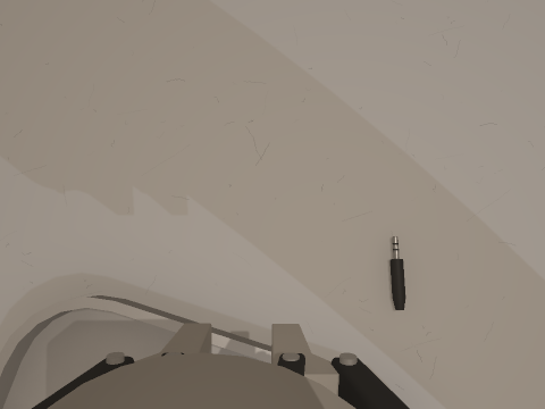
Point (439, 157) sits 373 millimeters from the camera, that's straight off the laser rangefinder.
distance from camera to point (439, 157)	373 millimeters
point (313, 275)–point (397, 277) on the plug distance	66 millimeters
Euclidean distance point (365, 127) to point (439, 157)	69 millimeters
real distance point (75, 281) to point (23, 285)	41 millimeters
